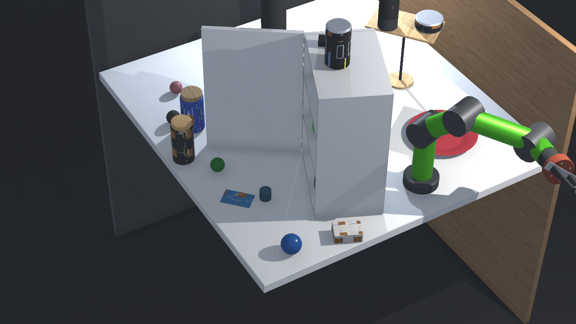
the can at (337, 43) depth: 2.93 m.
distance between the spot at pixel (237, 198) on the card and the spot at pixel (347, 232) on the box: 0.34 m.
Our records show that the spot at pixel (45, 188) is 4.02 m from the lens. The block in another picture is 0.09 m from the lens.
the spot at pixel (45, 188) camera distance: 4.02 m.
